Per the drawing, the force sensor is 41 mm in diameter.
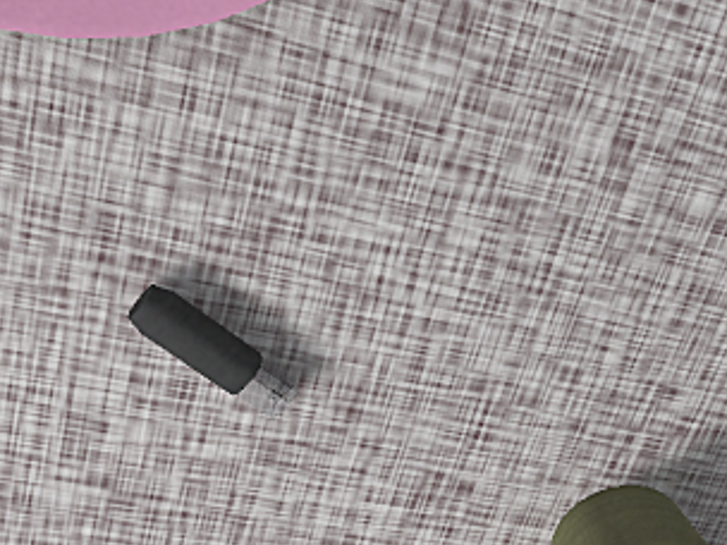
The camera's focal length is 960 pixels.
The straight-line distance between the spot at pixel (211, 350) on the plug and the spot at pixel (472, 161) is 93 mm.
